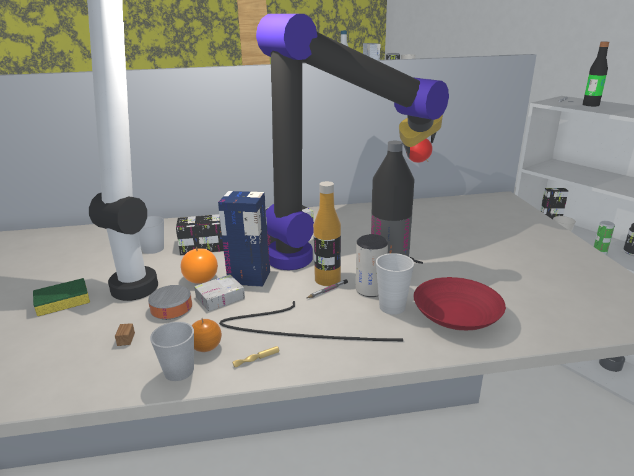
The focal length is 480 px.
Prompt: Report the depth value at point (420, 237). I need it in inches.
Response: Roughly 51.1 in.

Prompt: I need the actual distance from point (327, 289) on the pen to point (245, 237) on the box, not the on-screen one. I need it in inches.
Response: Roughly 8.3 in.

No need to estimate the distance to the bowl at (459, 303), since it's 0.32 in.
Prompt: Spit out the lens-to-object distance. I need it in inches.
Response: I think there's been a mix-up: it looks like 39.5 in, not 0.32 in.

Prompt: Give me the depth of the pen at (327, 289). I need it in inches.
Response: Roughly 41.7 in.

